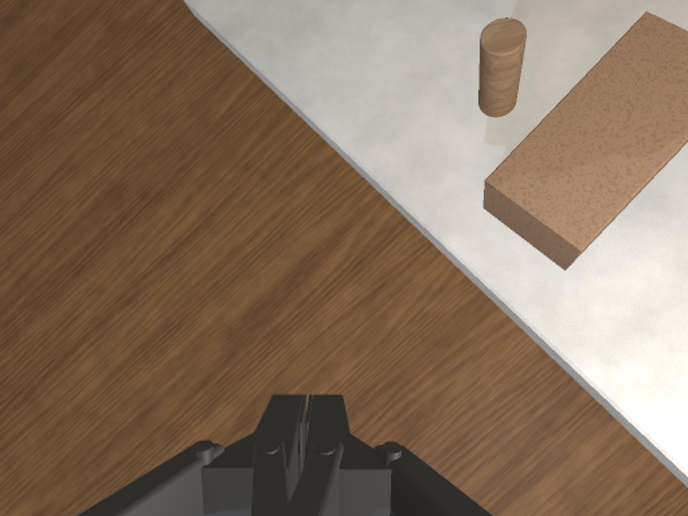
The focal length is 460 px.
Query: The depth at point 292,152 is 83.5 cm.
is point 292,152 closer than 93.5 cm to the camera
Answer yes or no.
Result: Yes
